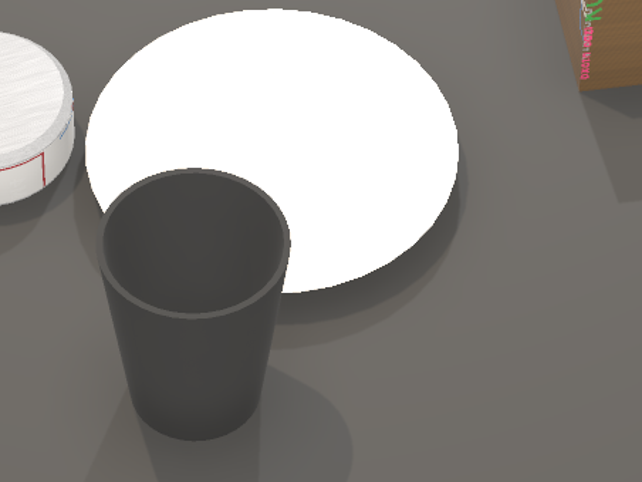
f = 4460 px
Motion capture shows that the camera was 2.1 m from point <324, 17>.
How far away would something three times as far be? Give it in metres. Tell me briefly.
It works out to 6.3 m.
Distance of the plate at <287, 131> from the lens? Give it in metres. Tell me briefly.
It's 2.07 m away.
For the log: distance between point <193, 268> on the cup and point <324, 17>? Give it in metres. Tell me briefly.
0.19 m
